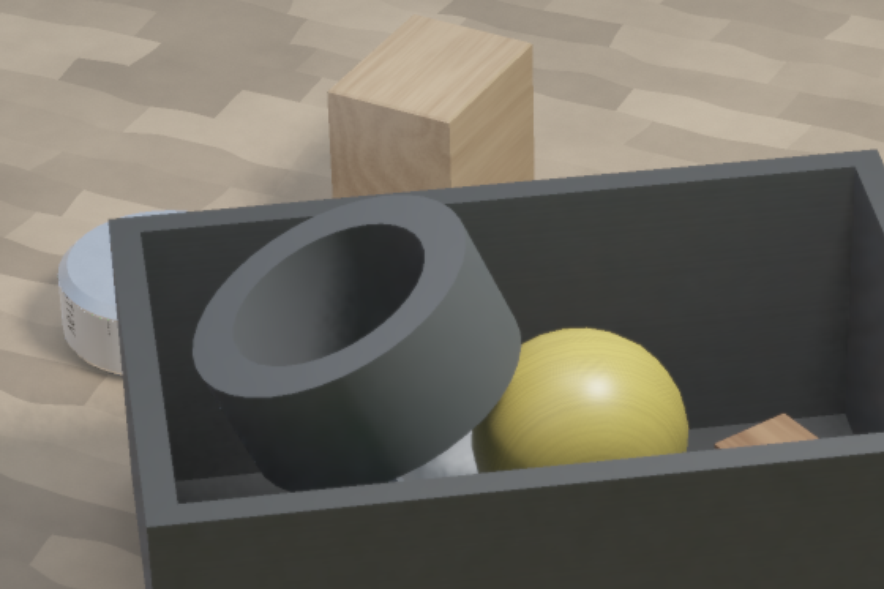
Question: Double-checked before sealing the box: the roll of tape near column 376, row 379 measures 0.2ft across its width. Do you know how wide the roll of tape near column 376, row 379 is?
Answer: The stated value is 0.2ft.

